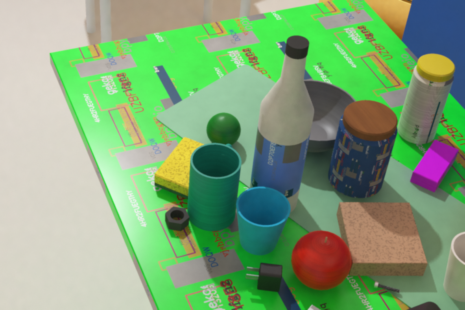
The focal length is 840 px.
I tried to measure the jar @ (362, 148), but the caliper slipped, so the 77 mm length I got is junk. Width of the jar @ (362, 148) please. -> Roughly 85 mm.
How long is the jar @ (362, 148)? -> Roughly 154 mm at its longest.
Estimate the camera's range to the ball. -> Somewhere near 1356 mm.
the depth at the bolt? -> Somewhere near 1191 mm.
